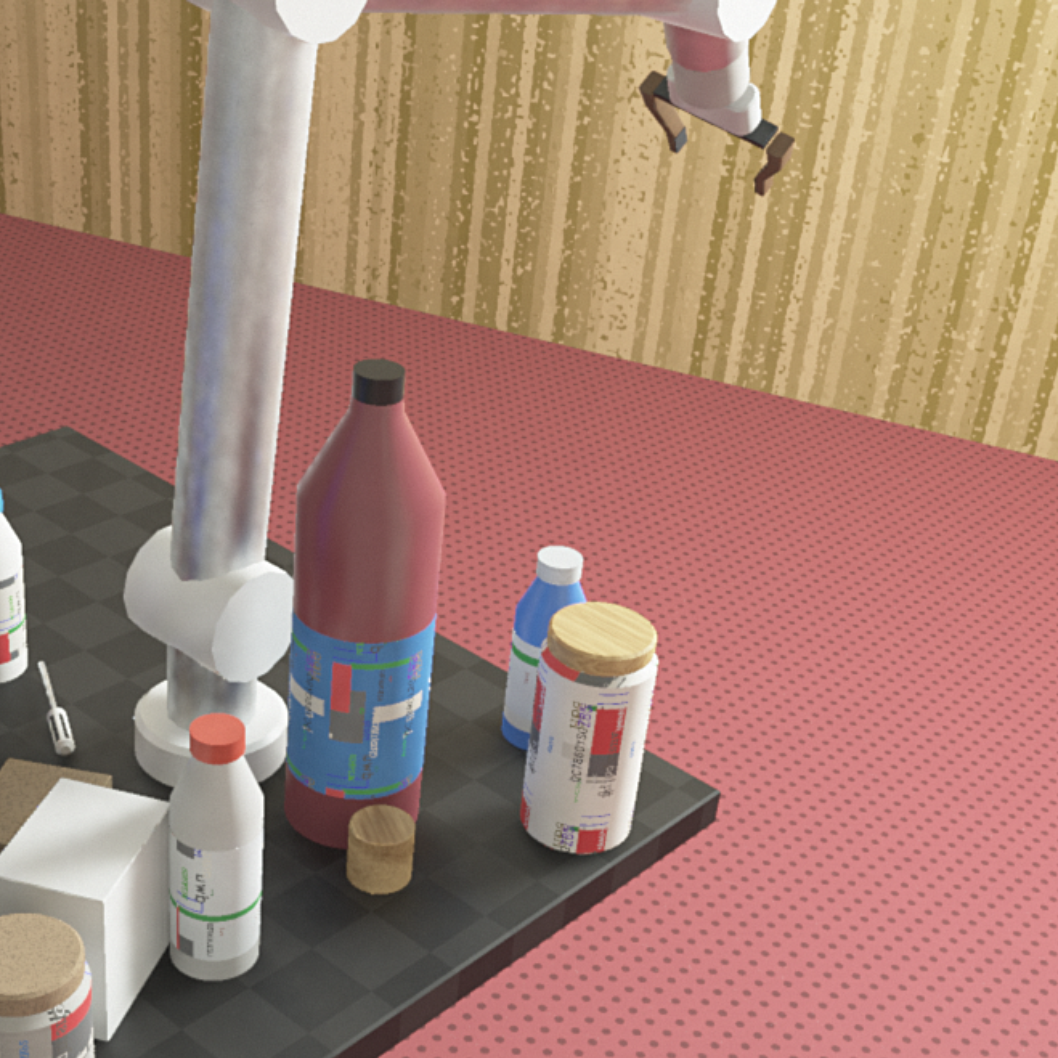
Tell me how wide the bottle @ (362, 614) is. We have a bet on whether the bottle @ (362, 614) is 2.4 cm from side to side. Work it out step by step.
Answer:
Depth ~ 106.2 cm
Endpoints: (292, 598), (436, 609)
Size in the image = sqrt((436 - 292)**2 + (609 - 598)**2) = 144 px
Focal length ~ 1780 px
True size = depth * size in the image / focal length = 106.2 * 144 / 1780 = 8.6 cm
